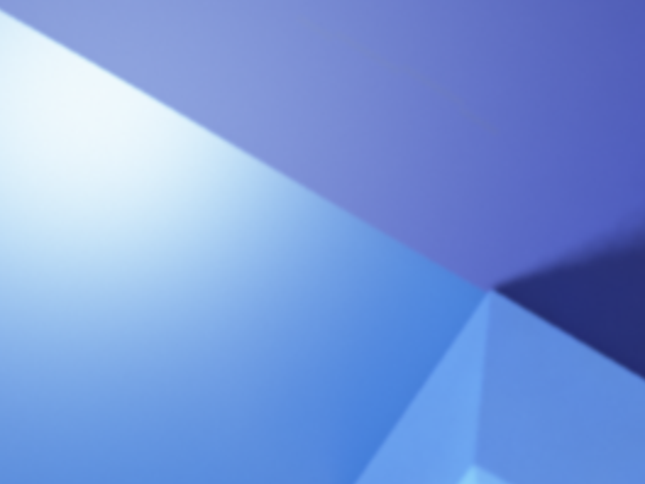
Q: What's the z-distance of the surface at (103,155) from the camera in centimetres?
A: Looks like 12.4 cm.
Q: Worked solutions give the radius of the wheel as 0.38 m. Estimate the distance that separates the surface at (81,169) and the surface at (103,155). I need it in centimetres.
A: Roughly 0.3 cm in a straight line.
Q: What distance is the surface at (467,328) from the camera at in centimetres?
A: Roughly 12 cm from the viewpoint.
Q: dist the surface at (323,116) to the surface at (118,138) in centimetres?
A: Around 2.3 cm, point to point.
